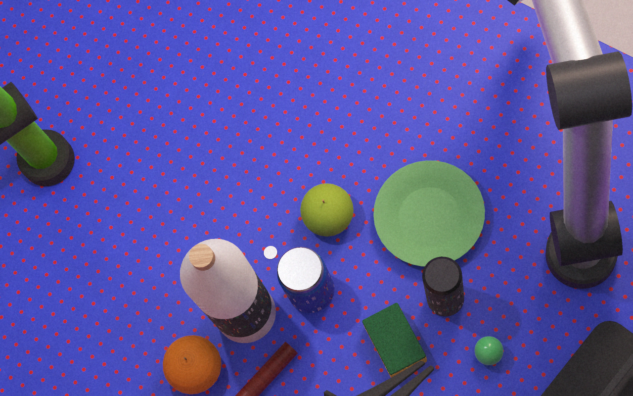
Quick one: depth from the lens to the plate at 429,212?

Around 1.93m.

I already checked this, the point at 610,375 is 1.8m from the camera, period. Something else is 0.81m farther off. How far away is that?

It works out to 2.61m.

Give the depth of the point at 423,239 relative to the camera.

Depth: 1.9m.

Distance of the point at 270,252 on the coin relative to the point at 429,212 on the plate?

I get 0.23m.

